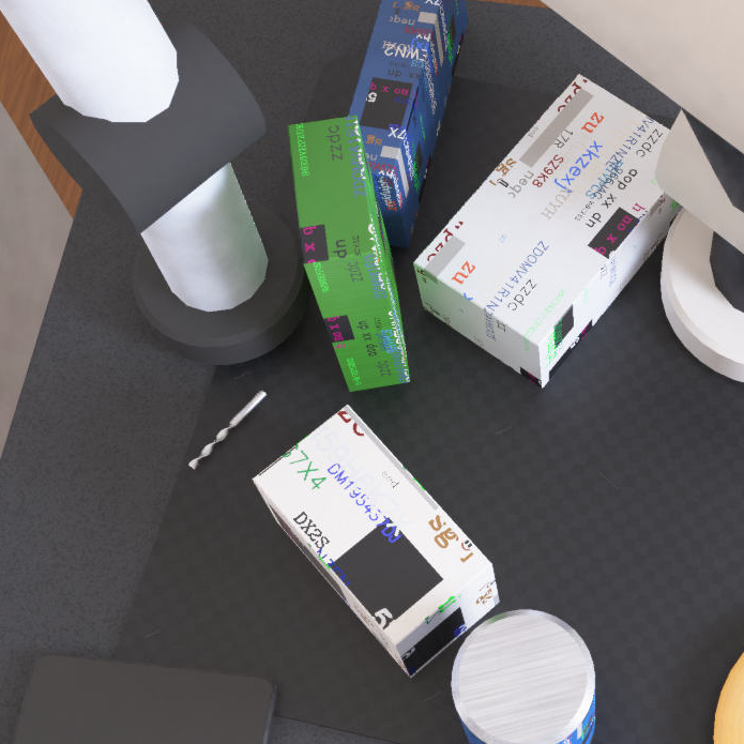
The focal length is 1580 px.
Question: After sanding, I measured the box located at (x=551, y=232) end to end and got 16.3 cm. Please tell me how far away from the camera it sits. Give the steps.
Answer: Actual size: about 16.3 cm (your figure)
Opposite edges: (467, 337), (647, 115)
Size in the image = sqrt((647 - 467)^2 + (337 - 115)^2) = 286 px
Distance = focal length * actual size / size in the image = 1580 * 16.3 / 286 = 90.0 cm
